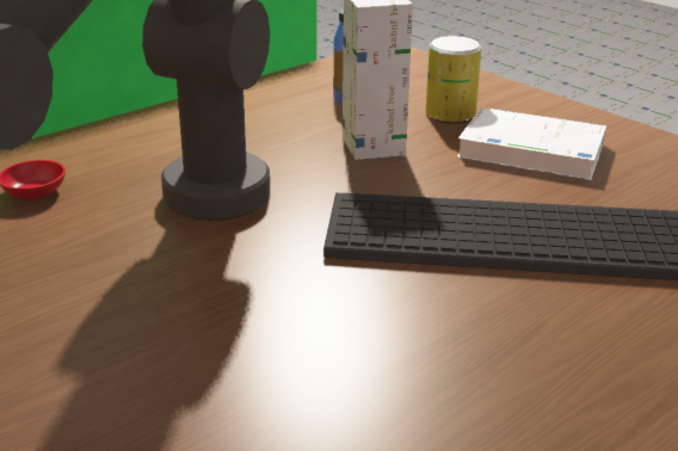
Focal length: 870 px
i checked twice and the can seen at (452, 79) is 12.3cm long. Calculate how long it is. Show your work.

Physical size: about 12.3 cm, as given
There's nothing to calculate: the length is 12.3 cm.
